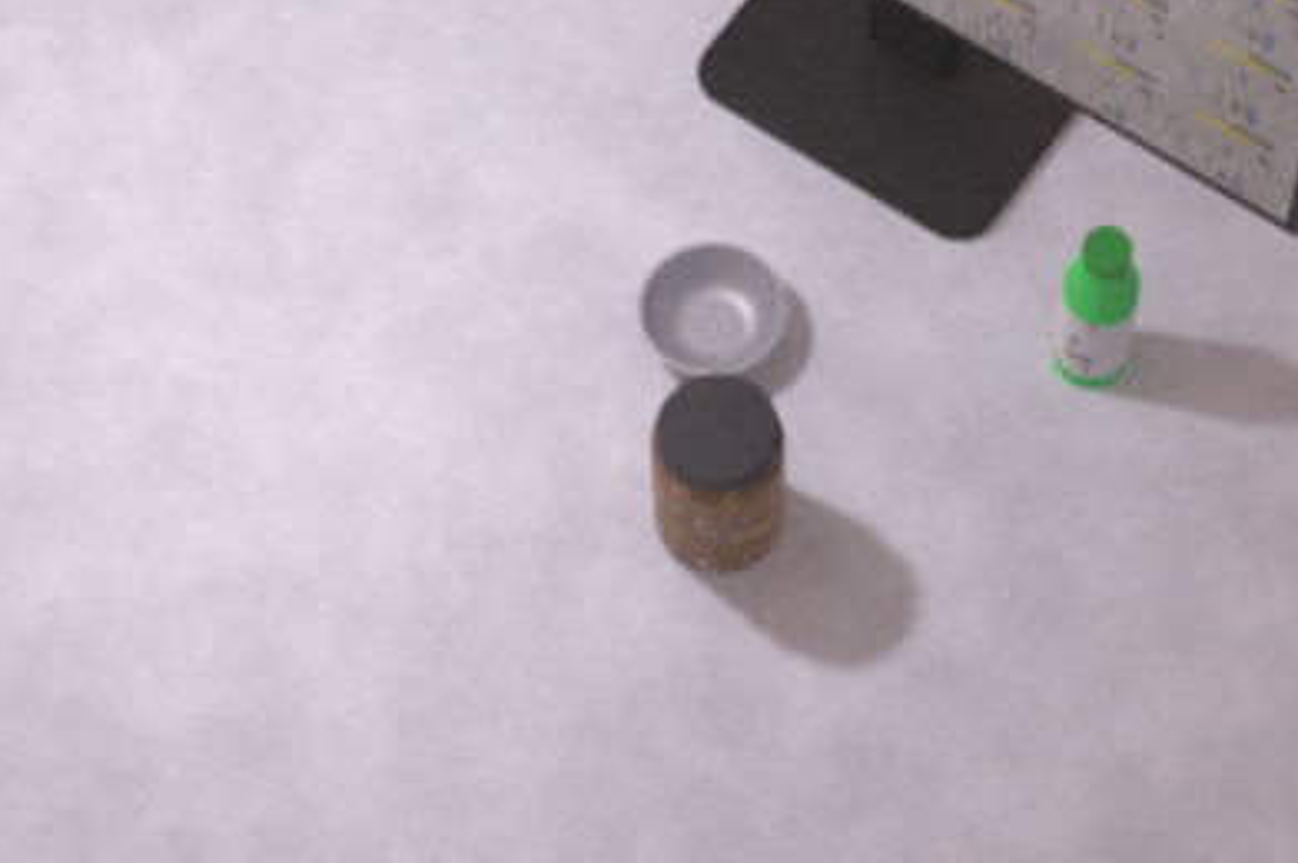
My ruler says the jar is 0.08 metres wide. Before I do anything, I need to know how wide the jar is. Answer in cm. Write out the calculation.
True size ≈ 8.0 cm (your figure)
No estimate is needed, so the answer is 8.0 cm.
